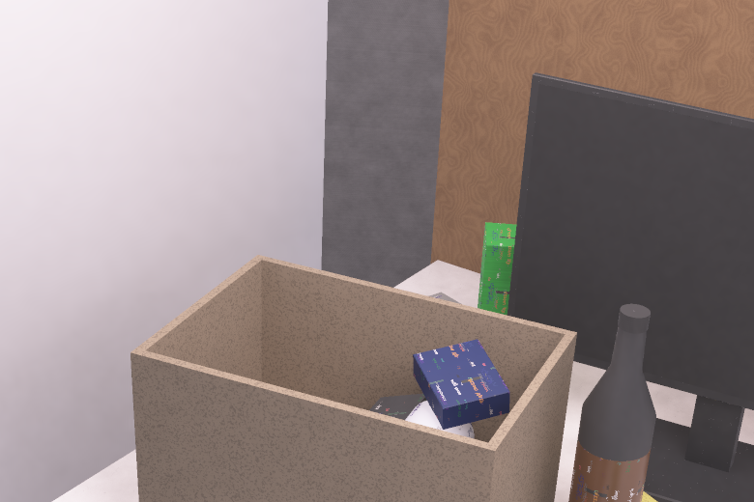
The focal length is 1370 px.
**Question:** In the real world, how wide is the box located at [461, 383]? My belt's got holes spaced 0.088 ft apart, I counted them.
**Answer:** ~0.3 ft

